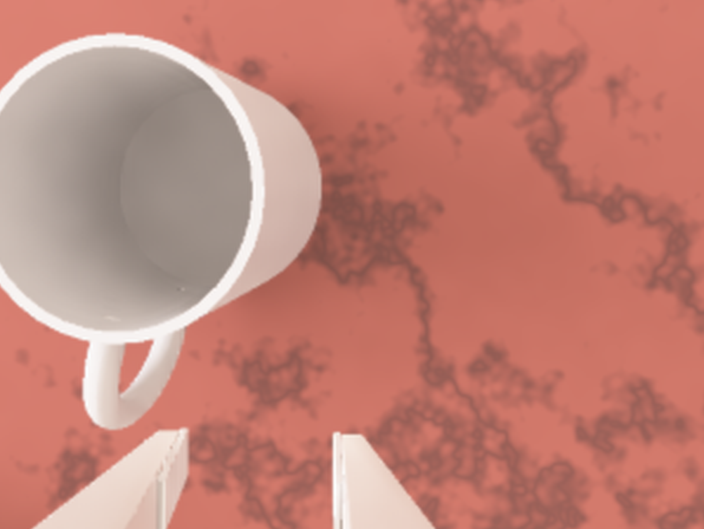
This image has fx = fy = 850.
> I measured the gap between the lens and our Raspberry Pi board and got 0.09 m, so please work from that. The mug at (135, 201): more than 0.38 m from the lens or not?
no
